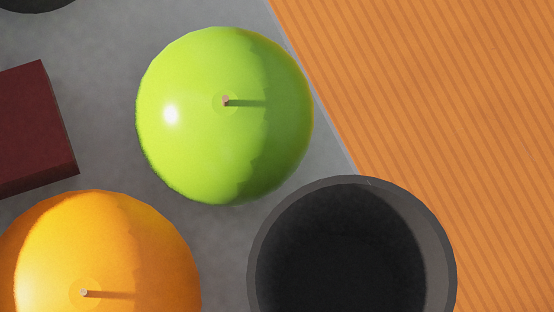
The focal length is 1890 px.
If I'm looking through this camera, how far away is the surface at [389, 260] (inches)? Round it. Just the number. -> 28
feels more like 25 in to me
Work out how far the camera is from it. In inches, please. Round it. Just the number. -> 28
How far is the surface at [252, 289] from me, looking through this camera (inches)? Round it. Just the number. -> 25
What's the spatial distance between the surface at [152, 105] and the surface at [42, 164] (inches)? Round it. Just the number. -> 2
